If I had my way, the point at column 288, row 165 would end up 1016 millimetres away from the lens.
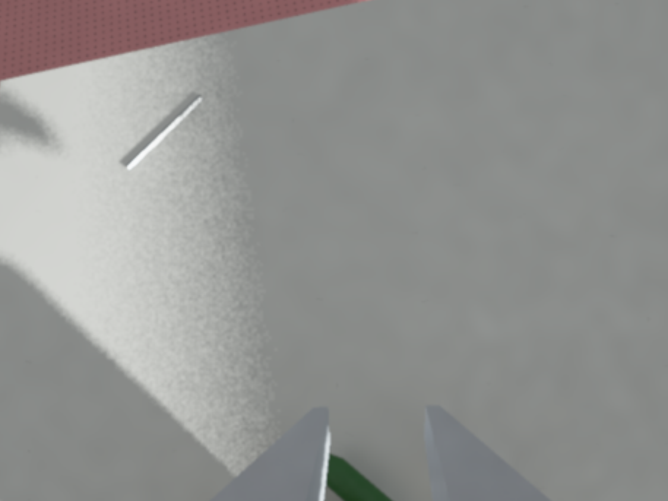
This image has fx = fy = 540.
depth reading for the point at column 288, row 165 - 315 millimetres
